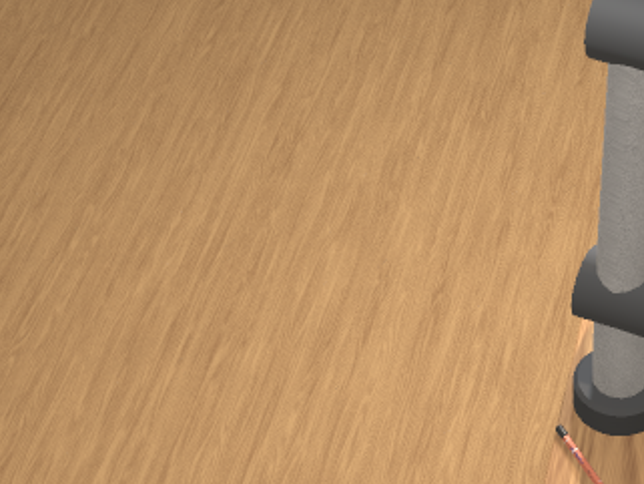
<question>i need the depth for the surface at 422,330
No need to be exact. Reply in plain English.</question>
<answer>Measured from the camera, the surface at 422,330 is 2.8 m away.</answer>
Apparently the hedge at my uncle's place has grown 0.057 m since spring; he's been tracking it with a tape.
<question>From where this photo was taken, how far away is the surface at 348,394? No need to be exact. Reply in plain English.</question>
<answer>The depth of the surface at 348,394 is 2.7 m.</answer>
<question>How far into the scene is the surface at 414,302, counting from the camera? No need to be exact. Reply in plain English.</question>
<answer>Seen from the camera, the surface at 414,302 lies at a depth of 2.8 m.</answer>
